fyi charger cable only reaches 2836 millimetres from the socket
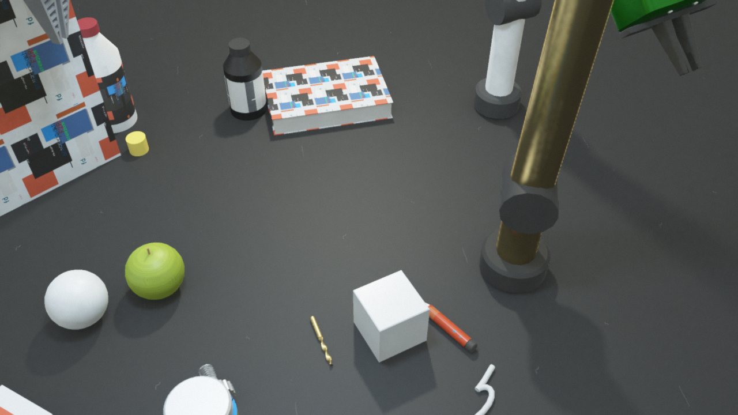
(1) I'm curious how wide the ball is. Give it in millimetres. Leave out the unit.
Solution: 65
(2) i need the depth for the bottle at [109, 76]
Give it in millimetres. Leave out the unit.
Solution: 1009
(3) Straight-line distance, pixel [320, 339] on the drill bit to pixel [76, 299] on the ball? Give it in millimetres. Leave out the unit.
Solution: 270
